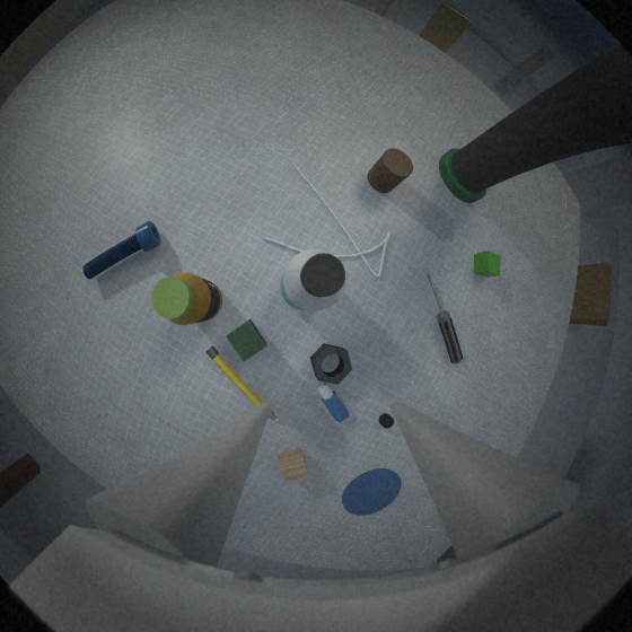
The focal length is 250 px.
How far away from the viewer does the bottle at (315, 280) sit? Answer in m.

0.17

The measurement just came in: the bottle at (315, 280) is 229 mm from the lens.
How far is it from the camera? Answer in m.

0.229

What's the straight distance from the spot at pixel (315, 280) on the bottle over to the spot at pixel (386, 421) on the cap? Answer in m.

0.284

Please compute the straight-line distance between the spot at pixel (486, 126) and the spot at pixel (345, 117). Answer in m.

0.442

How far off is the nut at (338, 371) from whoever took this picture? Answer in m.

0.368

